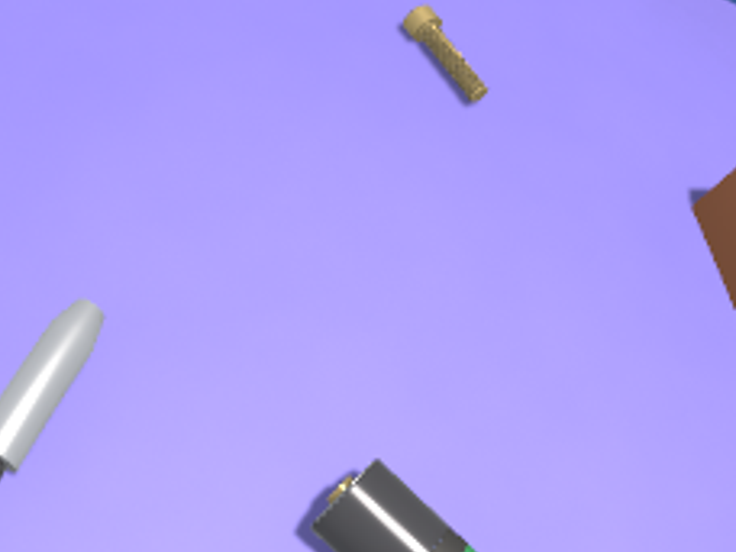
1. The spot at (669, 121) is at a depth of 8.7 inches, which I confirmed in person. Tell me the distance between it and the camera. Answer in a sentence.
The distance between the lens and the spot at (669, 121) is 8.7 inches.
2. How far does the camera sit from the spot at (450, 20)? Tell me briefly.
The camera depth at the spot at (450, 20) is 8.3 inches.
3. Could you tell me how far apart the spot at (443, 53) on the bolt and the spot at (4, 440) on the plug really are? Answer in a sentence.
The straight-line distance between the spot at (443, 53) on the bolt and the spot at (4, 440) on the plug is 5.2 inches.
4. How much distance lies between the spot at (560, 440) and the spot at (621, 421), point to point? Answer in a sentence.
Measured point to point, the spot at (560, 440) and the spot at (621, 421) are 0.7 inches apart.
